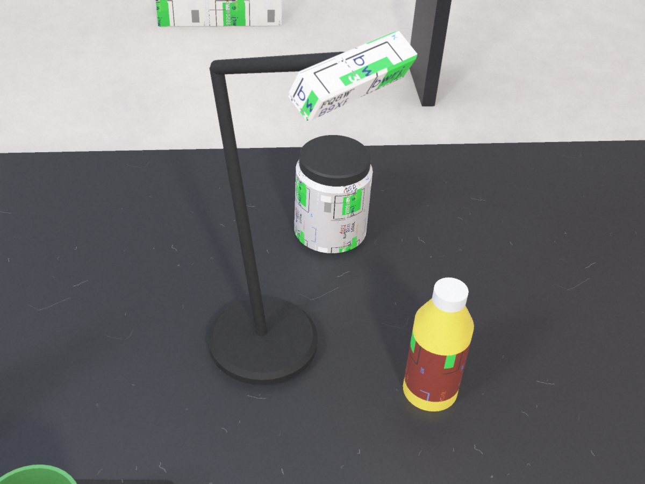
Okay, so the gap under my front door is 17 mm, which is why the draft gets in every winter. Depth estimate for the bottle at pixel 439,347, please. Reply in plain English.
I'd estimate 739 mm.

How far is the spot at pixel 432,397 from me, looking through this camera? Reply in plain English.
Depth: 786 mm.

